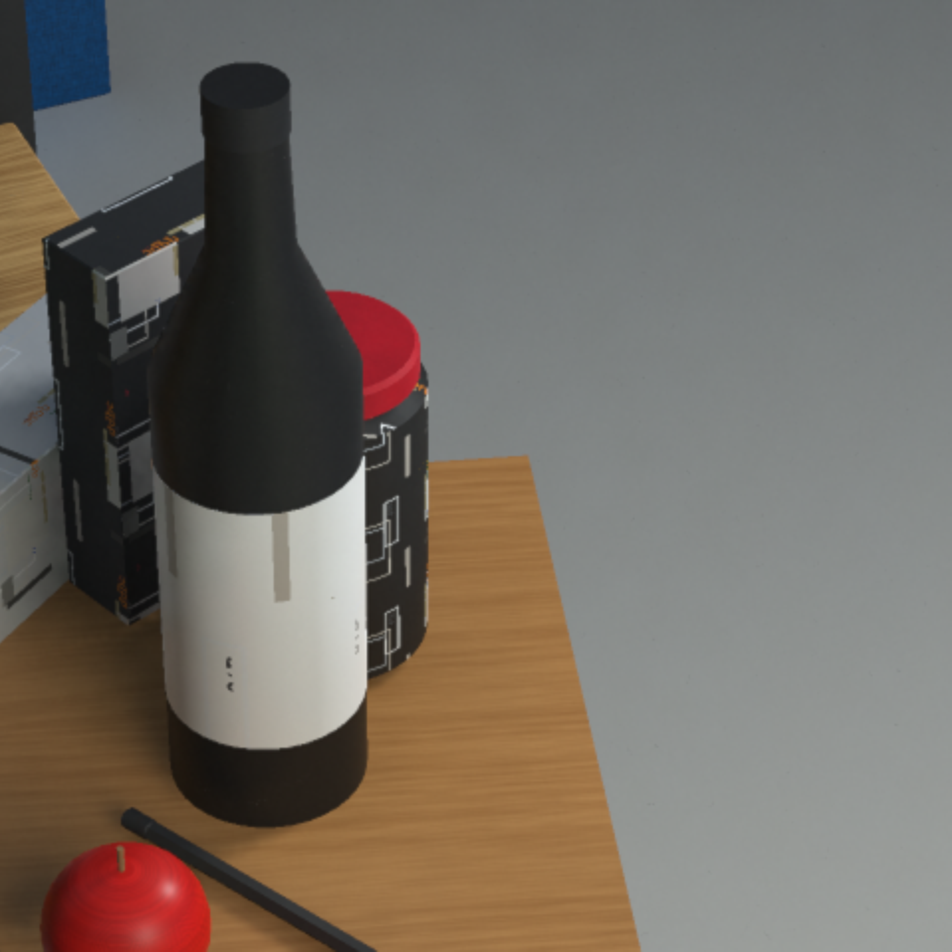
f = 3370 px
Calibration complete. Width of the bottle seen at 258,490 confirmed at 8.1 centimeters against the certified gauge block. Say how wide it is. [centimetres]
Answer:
8.1
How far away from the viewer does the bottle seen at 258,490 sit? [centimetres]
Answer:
127
